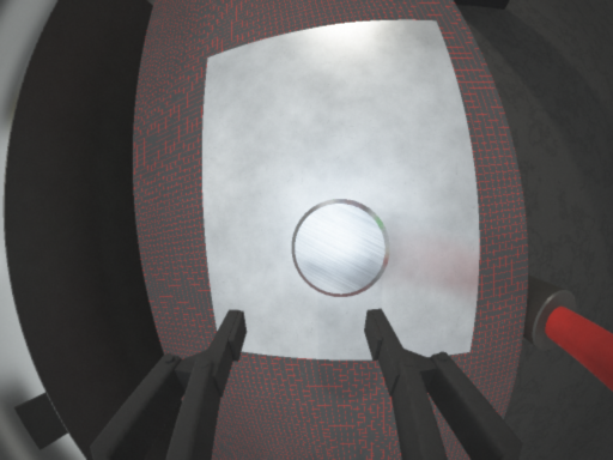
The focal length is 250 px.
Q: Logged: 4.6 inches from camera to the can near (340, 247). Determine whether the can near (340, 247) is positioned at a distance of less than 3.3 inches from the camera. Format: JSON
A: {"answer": false}
